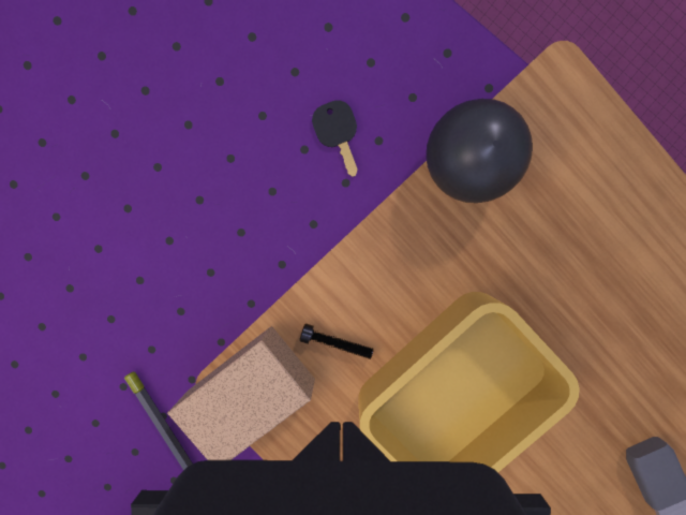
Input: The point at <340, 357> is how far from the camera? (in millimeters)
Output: The point at <340, 357> has a depth from the camera of 269 millimetres.
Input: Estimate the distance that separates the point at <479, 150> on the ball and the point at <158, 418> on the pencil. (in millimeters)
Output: Measured in 3D, the distance from the point at <479, 150> on the ball to the point at <158, 418> on the pencil is 263 millimetres.
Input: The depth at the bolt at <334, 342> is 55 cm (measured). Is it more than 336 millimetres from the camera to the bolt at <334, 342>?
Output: Yes
